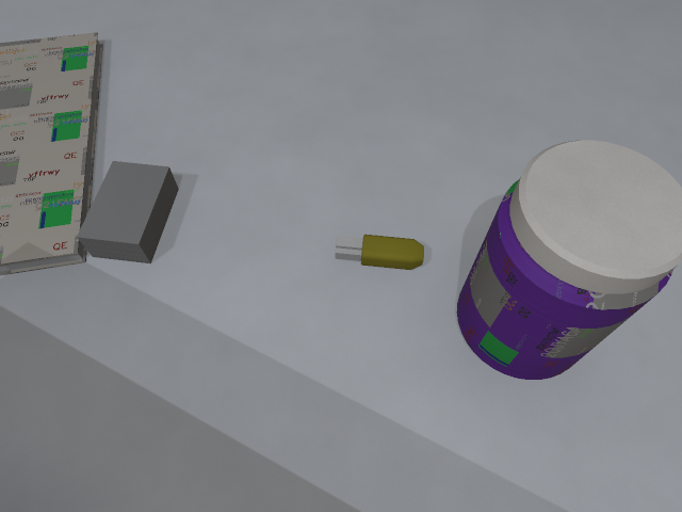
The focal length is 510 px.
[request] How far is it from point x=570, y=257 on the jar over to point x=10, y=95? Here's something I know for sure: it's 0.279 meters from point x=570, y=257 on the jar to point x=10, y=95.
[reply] 0.279 meters.
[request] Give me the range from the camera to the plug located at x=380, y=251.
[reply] About 0.214 meters.
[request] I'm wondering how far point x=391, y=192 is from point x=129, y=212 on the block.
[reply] About 0.118 meters.
